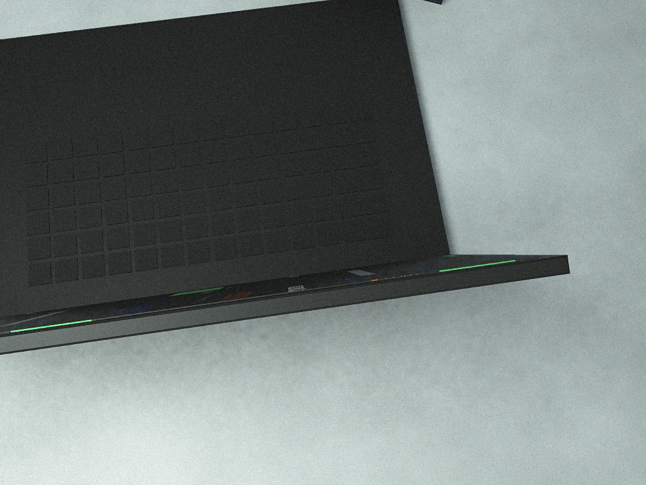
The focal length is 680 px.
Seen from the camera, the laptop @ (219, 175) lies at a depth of 51 centimetres.
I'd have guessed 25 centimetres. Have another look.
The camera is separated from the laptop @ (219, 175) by 51 centimetres.
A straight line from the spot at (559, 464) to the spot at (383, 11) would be 37 centimetres long.
